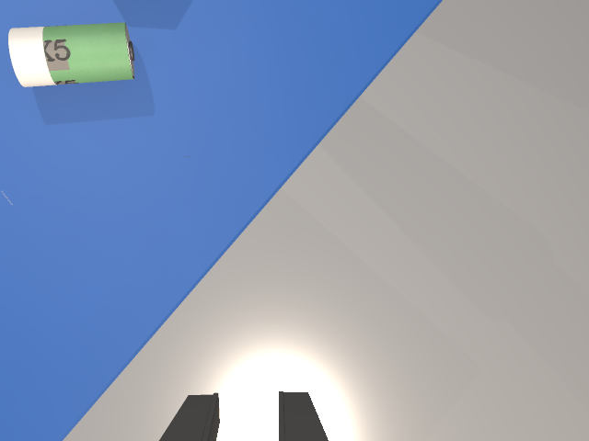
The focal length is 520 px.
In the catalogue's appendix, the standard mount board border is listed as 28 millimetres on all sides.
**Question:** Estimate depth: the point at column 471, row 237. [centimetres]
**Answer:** Depth: 113.3 cm.

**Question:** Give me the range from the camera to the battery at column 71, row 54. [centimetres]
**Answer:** About 23.3 cm from the camera.

